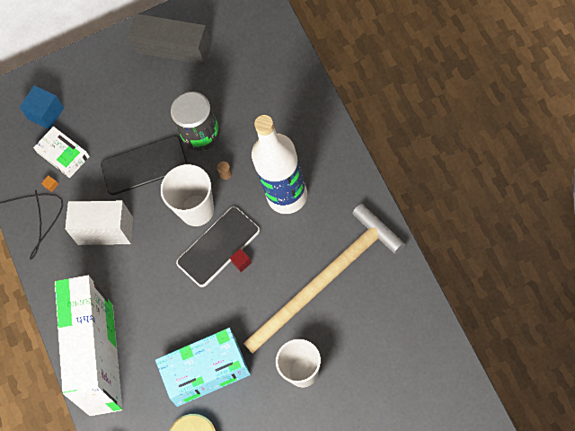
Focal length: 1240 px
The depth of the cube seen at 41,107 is 239cm.
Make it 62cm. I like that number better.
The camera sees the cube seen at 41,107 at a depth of 239cm.
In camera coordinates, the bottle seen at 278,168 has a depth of 212cm.
